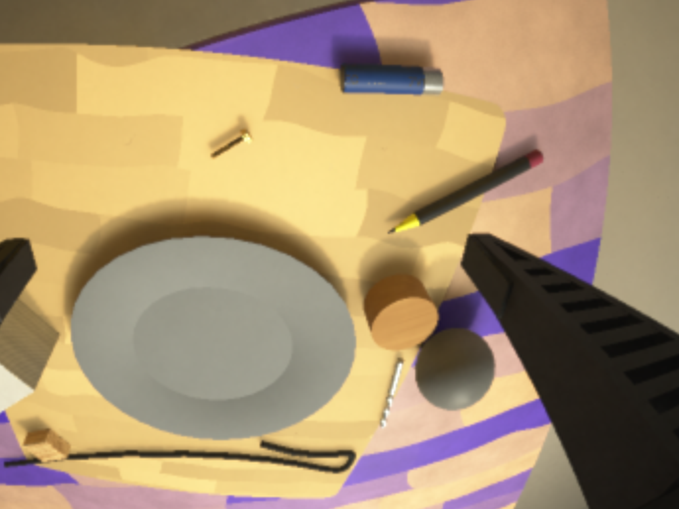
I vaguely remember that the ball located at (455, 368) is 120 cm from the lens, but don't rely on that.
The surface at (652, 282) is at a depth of 49.7 cm.
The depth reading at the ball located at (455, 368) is 26.8 cm.
